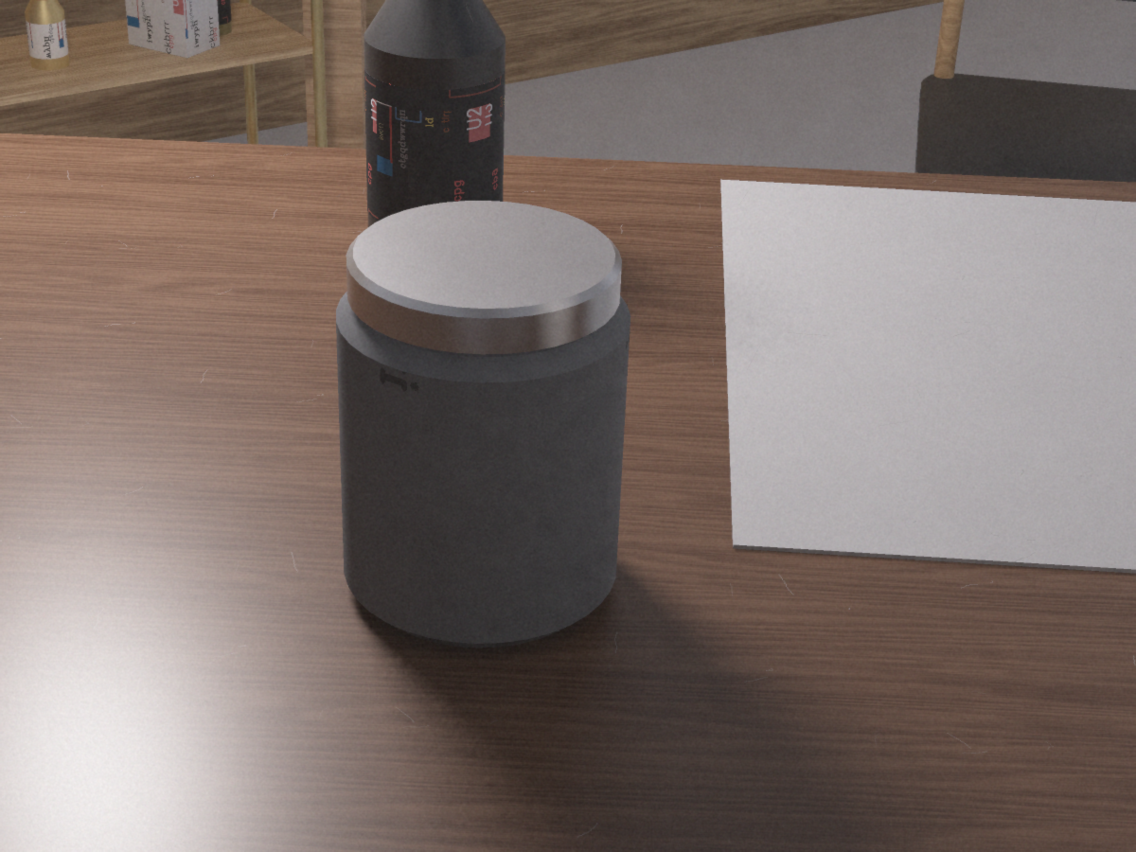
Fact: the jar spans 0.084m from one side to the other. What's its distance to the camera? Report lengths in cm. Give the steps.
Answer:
True size ~ 8.4 cm (as stated)
Edge pixels: (339, 424), (624, 424)
Size in pixels = 624 - 339 = 285 px
Focal length ~ 1830 px
Distance from the camera = focal length * true size / size in pixels = 1830 * 8.4 / 285 = 53.9 cm
